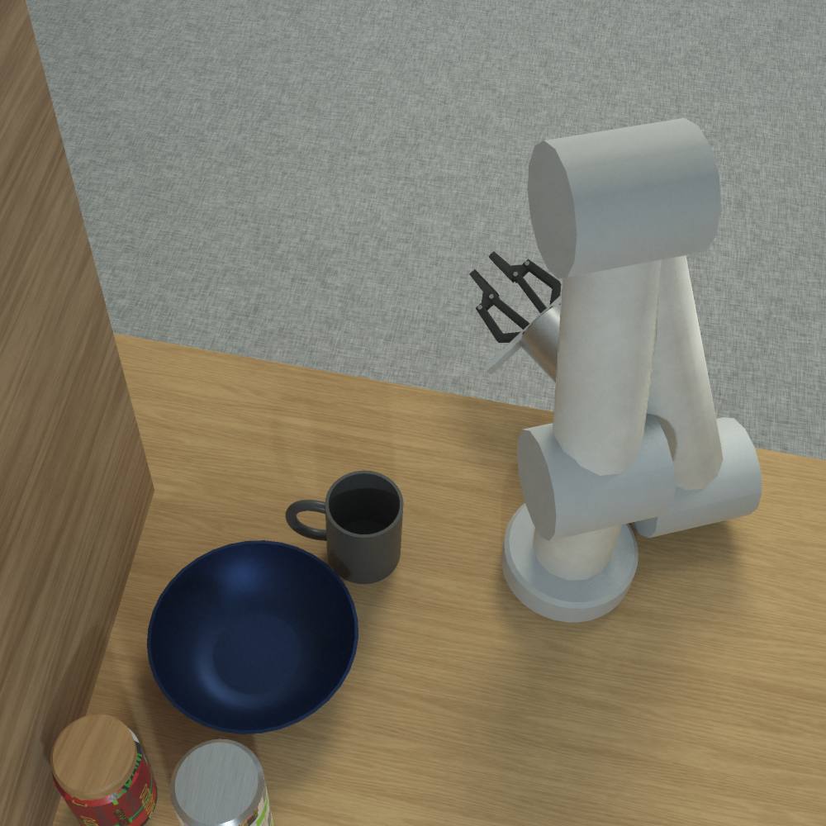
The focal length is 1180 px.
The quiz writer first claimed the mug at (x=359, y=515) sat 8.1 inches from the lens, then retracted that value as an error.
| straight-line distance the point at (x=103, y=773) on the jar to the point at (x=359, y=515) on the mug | 13.3 inches |
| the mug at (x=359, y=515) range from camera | 42.7 inches |
